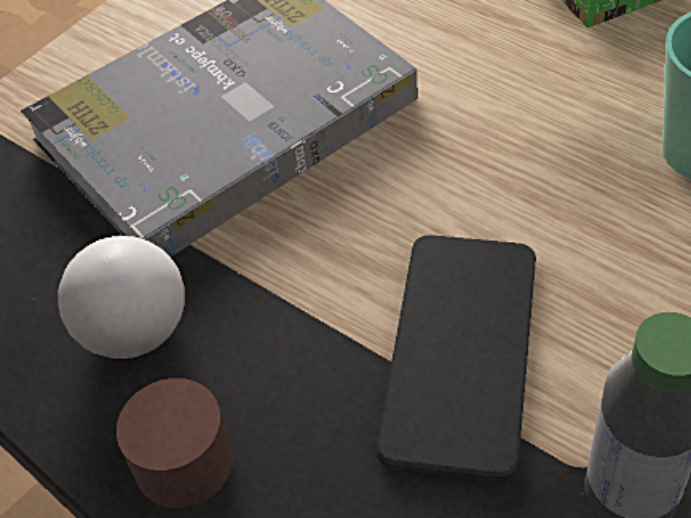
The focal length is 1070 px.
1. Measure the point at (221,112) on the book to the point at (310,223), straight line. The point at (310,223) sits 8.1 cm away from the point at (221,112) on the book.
8.1 cm.
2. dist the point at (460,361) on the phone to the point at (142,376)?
14.8 cm.
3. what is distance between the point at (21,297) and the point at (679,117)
33.9 cm.
